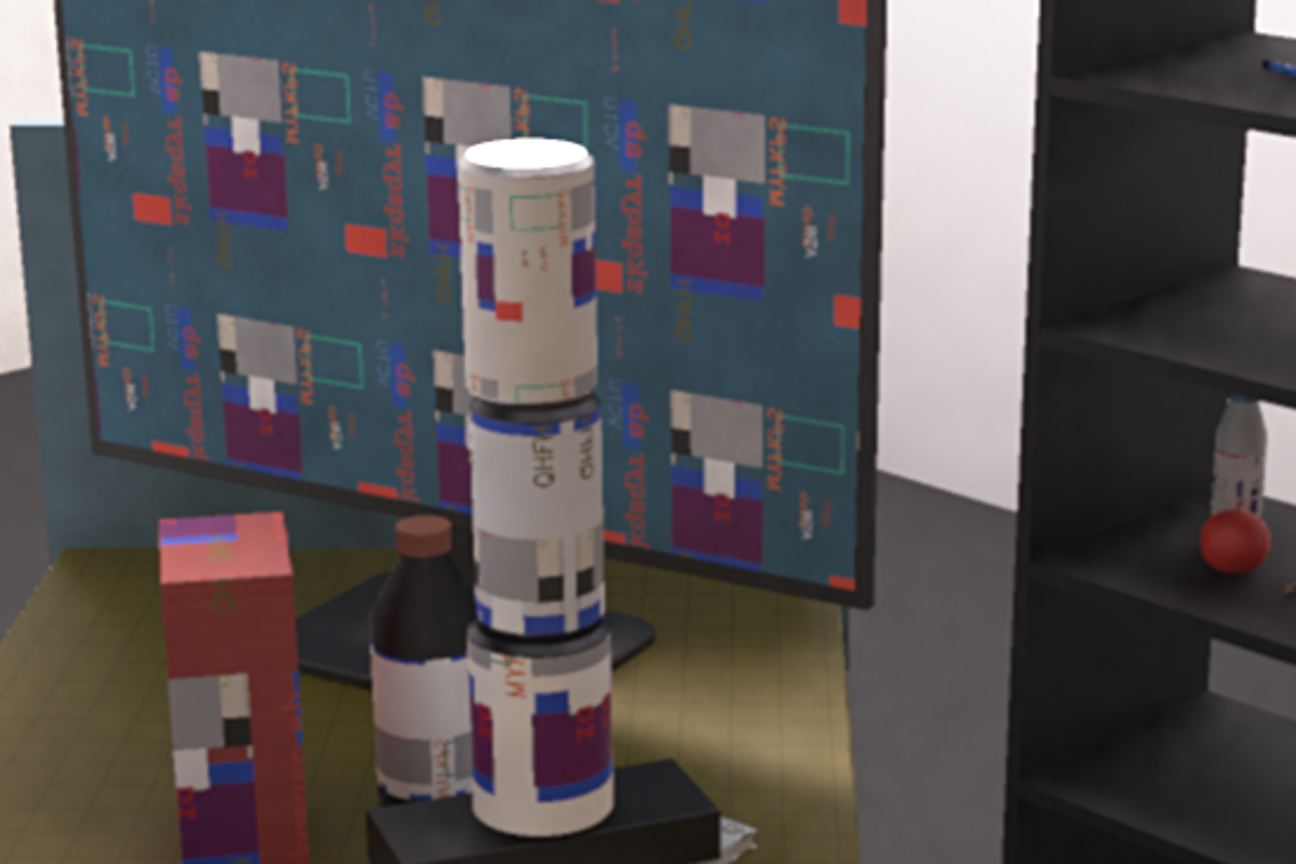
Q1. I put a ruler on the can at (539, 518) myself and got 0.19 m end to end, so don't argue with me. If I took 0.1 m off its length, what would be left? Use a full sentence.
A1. It works out to 0.09 m.

